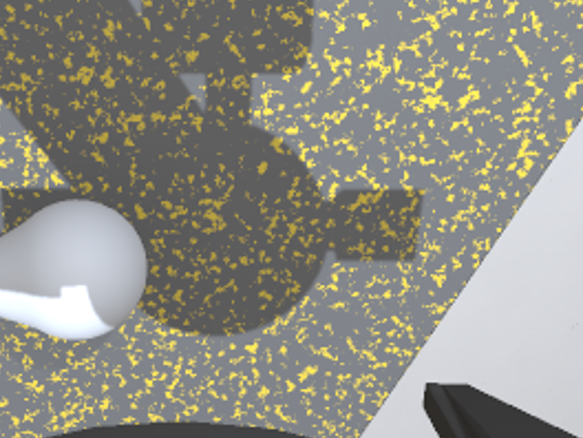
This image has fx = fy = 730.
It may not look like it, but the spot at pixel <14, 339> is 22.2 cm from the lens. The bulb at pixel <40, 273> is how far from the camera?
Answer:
The camera is 17.7 cm from the bulb at pixel <40, 273>.
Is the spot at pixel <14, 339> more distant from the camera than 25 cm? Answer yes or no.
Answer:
No
